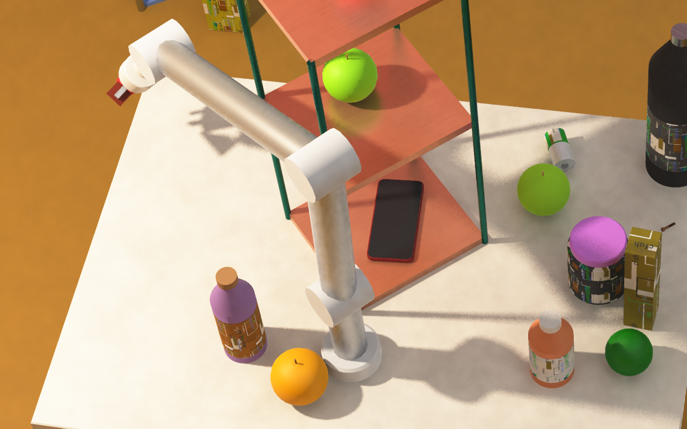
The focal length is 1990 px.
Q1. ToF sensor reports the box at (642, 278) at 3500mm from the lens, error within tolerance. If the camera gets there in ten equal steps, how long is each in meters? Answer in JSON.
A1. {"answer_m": 0.35}

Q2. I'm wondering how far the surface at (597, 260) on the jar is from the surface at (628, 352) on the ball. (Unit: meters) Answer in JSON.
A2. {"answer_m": 0.17}

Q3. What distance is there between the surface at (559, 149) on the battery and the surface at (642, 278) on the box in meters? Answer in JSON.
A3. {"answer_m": 0.43}

